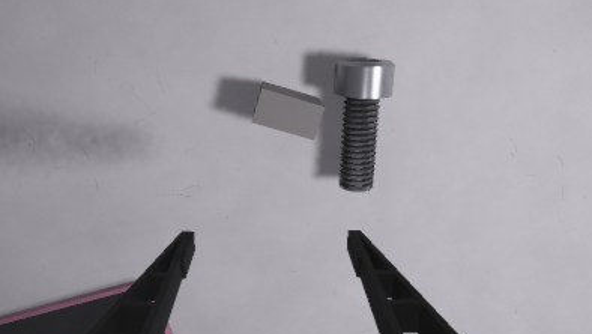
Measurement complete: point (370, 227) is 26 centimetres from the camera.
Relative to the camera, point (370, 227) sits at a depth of 26 centimetres.
